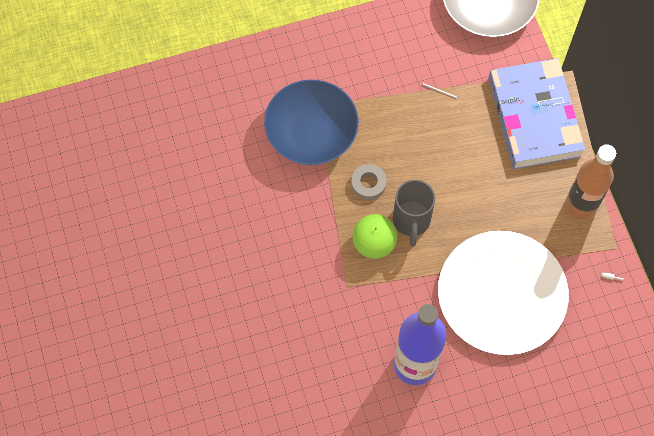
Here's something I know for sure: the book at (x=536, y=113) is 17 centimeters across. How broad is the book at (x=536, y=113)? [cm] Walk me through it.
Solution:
Physical span ≈ 17.0 cm (your figure)
Answer: 17.0 cm
